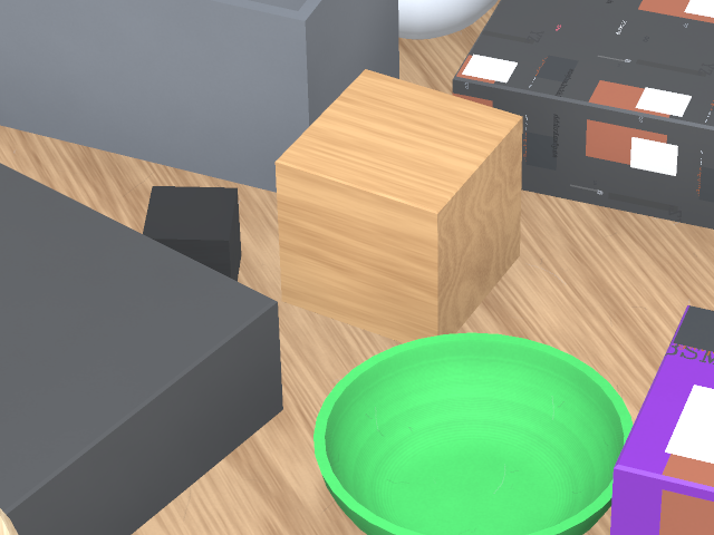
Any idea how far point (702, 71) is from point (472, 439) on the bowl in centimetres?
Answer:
15.1
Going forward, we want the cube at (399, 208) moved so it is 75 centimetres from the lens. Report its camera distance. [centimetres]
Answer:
76.8
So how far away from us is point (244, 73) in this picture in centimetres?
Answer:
83.3
